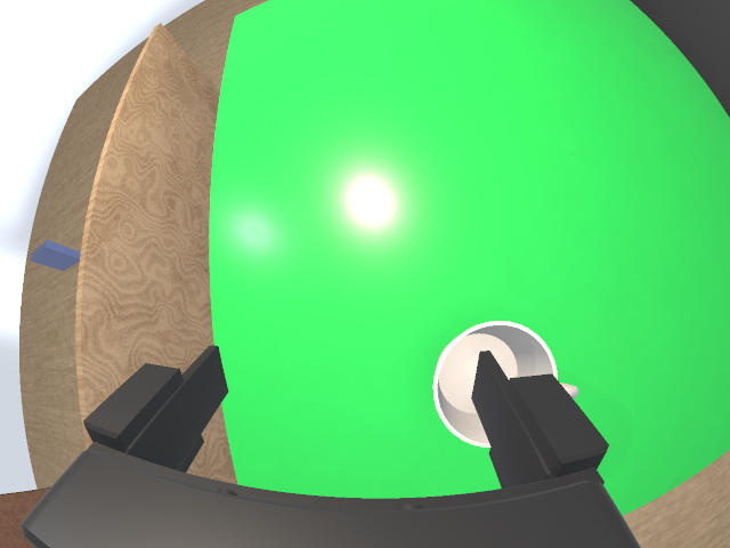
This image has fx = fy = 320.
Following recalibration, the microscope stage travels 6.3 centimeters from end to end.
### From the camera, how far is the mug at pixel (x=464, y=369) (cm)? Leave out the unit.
30.2

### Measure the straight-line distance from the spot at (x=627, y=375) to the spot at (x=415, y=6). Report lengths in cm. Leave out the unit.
67.6

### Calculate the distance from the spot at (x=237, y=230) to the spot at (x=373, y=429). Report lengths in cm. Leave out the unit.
30.4

